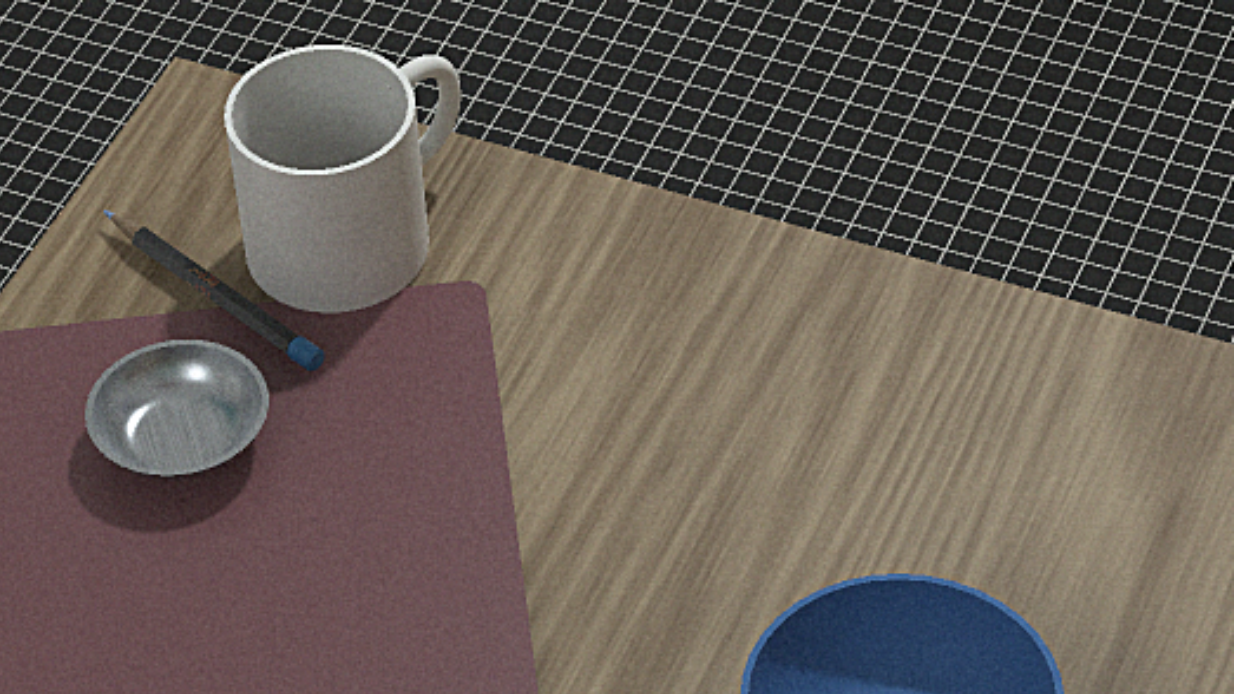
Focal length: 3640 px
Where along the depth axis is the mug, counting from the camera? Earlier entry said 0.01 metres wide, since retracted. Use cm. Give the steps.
Real span ~ 8.0 cm
Endpoints: (234, 178), (421, 178)
Apparent span = 421 - 234 = 187 px
Distance from the camera = focal length * real span / apparent span = 3640 * 8.0 / 187 = 155.7 cm
